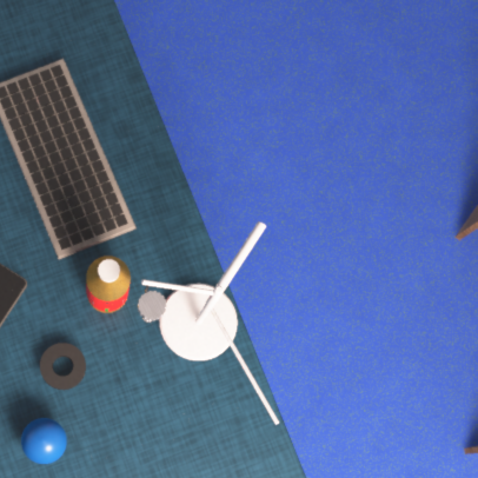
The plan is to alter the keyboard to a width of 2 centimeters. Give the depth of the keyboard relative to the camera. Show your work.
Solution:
Actual span ≈ 12.8 cm
Edge pixels: (24, 173), (99, 142)
Span in the image = √((99 - 24)² + (173 - 142)²) = 81 px
Focal length ≈ 1060 px
Distance = focal length · actual span / span in the image = 1060 · 12.8 / 81 = 167.5 cm
